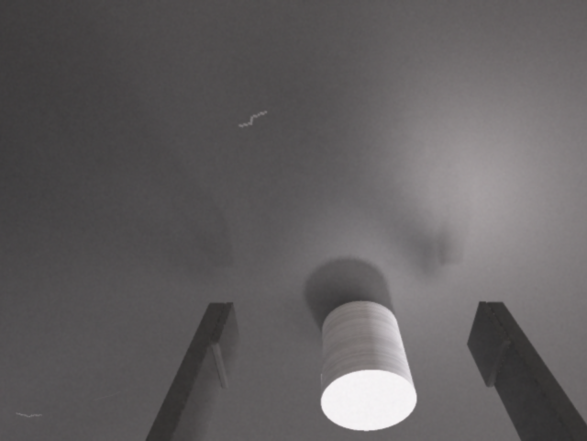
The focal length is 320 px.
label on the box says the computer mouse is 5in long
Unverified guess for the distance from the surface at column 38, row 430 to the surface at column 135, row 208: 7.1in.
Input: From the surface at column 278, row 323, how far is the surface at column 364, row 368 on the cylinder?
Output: 1.7in
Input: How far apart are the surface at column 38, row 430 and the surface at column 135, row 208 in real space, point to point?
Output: 5.7in
